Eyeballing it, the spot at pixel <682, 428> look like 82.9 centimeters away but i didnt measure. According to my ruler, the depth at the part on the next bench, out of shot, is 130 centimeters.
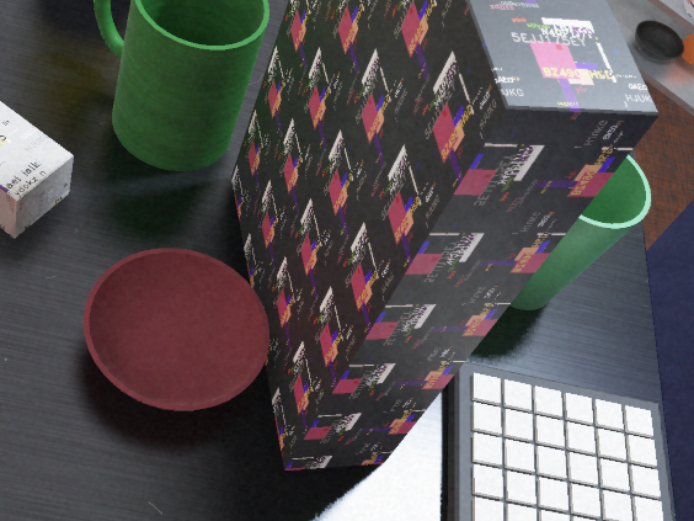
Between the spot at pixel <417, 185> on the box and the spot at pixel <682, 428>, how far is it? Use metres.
The distance from the spot at pixel <417, 185> on the box to the spot at pixel <682, 428> is 0.571 m.
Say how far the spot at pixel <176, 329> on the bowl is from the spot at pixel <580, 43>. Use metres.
A straight line from the spot at pixel <176, 329> on the bowl to the spot at pixel <580, 43> would be 0.3 m long.
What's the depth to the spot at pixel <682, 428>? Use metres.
The distance from the camera to the spot at pixel <682, 428> is 0.88 m.
